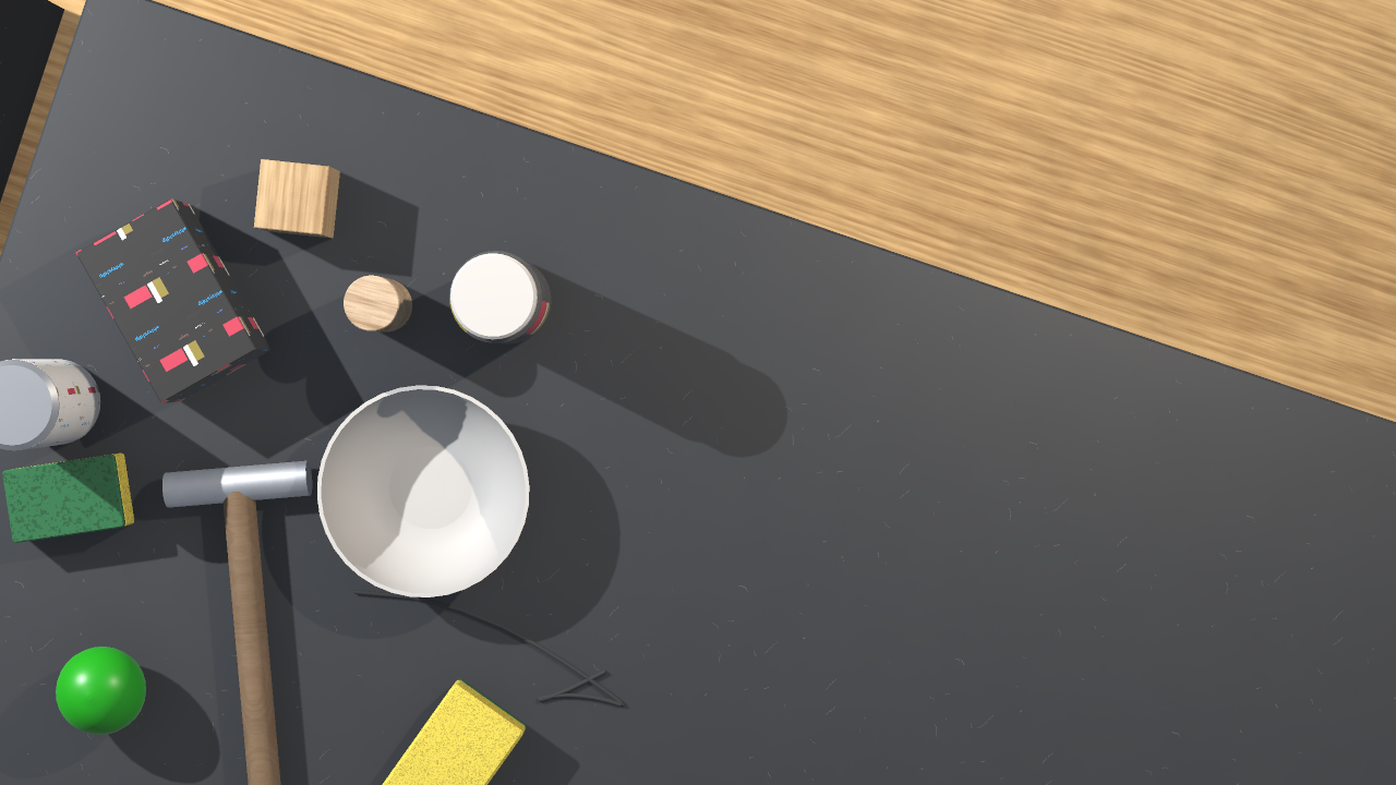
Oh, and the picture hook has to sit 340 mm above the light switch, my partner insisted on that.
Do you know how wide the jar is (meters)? around 0.07 metres
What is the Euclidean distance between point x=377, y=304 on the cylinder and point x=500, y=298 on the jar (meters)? around 0.11 metres
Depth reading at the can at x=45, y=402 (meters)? around 1.64 metres
